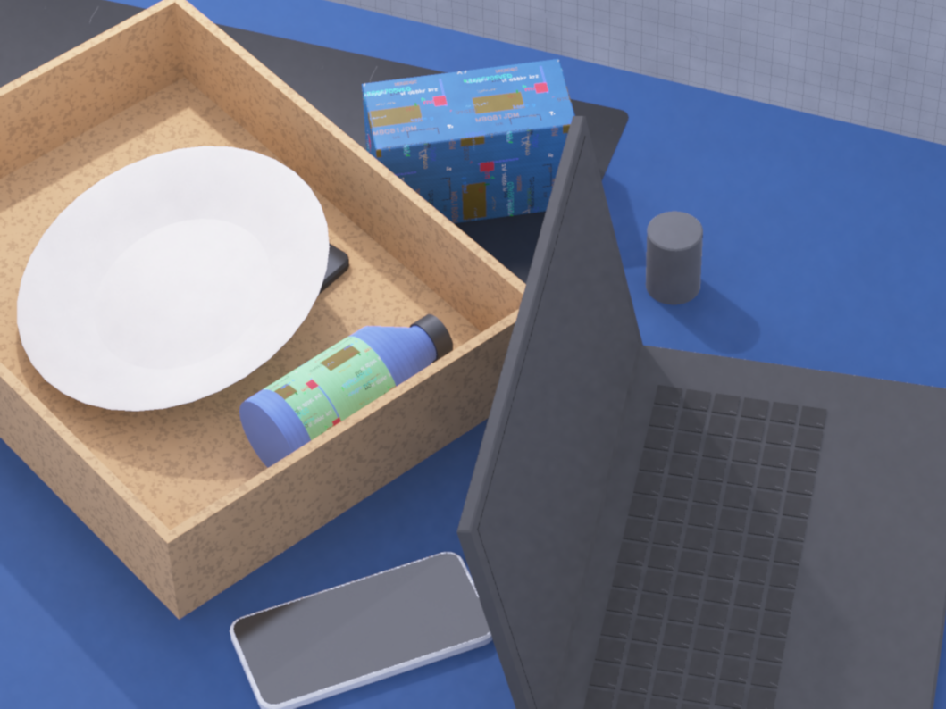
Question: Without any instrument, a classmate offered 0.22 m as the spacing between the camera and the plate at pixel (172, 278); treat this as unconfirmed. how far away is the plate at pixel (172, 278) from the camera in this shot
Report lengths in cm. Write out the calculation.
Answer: Real size ≈ 21.6 cm
Edges: (28, 357), (316, 200)
Size in the image = √((316 − 28)² + (357 − 200)²) = 328 px
Focal length ≈ 3010 px
Distance from the camera = focal length × real size / size in the image = 3010 × 21.6 / 328 = 198.2 cm
